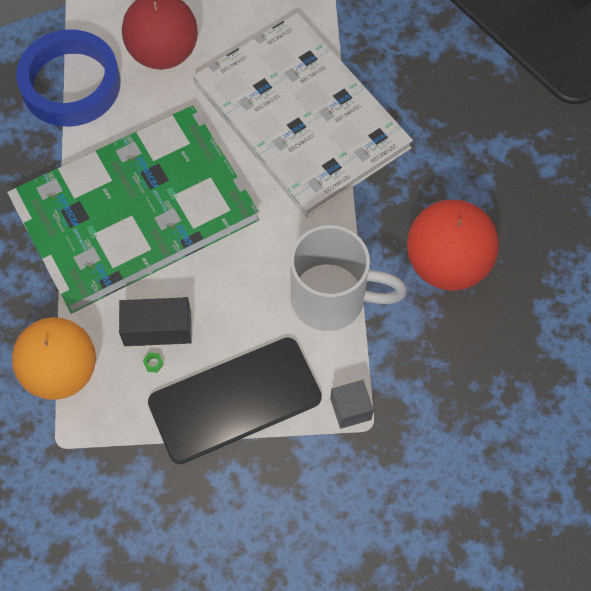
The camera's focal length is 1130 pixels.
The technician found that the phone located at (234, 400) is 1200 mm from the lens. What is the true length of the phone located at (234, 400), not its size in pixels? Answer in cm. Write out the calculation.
Depth = 120.0 cm (given)
Edge pixels: (159, 431), (309, 367)
Size in pixels = sqrt((309 - 159)^2 + (431 - 367)^2) = 163 px
True size = depth * size in pixels / focal length = 120.0 * 163 / 1130 = 17.3 cm
